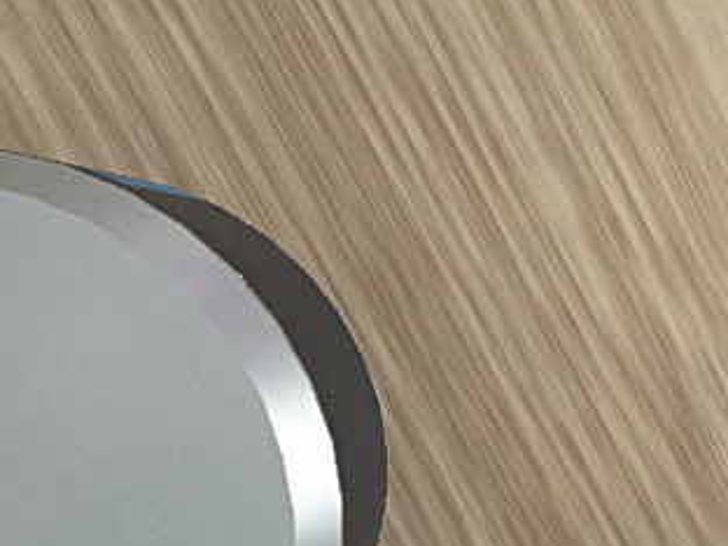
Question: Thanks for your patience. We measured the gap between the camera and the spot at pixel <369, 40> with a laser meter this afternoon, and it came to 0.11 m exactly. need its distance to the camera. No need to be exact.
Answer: 0.11 m

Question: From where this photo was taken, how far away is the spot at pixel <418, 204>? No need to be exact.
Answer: Around 0.11 m

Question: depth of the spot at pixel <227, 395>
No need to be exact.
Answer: Around 0.08 m

